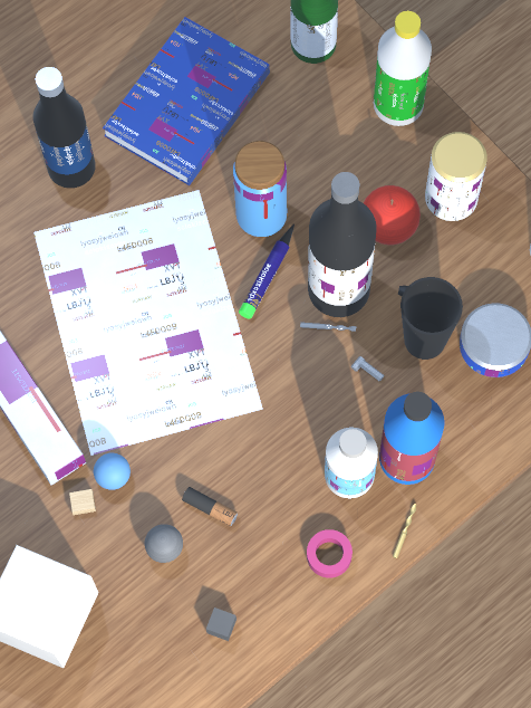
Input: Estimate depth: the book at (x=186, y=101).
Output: 2.3 metres
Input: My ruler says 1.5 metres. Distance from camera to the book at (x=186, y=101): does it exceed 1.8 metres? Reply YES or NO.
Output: NO
